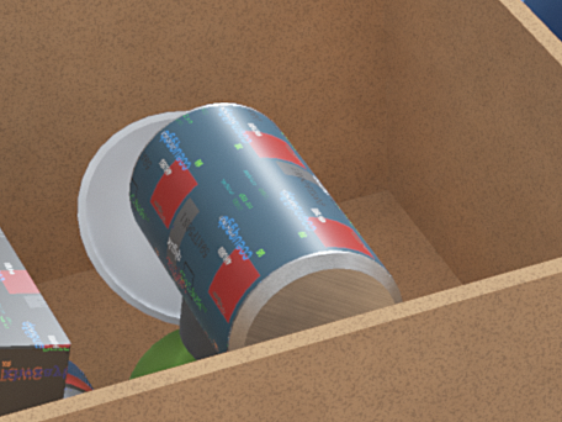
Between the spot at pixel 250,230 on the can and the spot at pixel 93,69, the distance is 23.2 cm.
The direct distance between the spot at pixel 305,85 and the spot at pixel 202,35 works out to 6.1 cm.
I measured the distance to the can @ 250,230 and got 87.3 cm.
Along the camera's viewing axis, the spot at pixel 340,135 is 114.9 cm out.
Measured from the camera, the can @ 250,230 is 87.3 cm away.
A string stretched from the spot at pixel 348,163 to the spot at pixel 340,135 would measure 1.7 cm.
